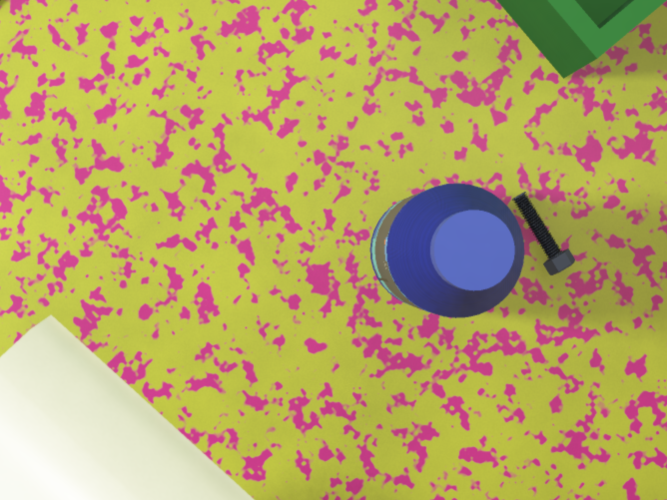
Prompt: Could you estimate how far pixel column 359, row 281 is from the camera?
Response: 28.6 inches

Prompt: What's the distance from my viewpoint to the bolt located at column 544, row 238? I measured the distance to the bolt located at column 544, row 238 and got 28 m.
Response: That 28 m doesn't fit this picture. I'd estimate 28.4 inches.

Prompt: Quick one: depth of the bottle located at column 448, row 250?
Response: 22 inches

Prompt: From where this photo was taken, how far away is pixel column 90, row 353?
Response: 13 inches

